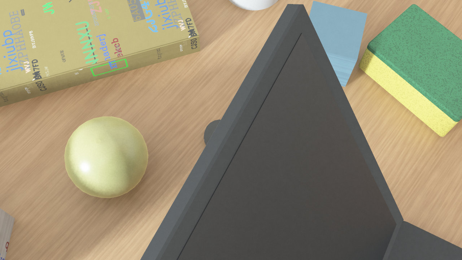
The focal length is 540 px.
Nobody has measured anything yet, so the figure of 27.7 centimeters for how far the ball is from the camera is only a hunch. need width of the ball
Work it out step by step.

Depth ~ 36.3 cm
Edges: (64, 157), (148, 157)
Span in pixels = 148 - 64 = 84 px
True span = depth * span in pixels / focal length = 36.3 * 84 / 540 = 5.6 cm
